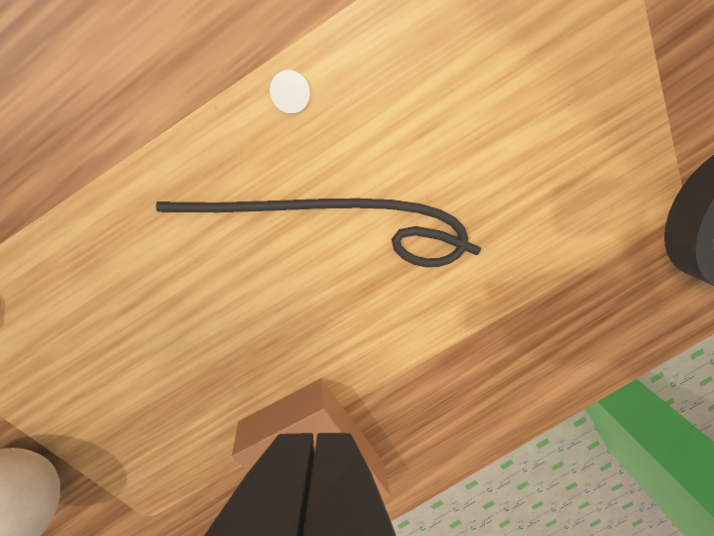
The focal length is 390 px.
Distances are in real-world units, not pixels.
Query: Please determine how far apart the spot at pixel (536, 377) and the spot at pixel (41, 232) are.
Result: 35.4cm
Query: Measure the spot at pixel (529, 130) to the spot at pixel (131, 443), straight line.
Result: 34.5cm
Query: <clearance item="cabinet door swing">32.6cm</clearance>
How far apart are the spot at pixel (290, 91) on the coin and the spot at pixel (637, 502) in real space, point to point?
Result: 215.6cm
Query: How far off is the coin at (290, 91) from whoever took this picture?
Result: 20.6cm
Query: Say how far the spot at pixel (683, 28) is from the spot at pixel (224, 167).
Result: 27.5cm
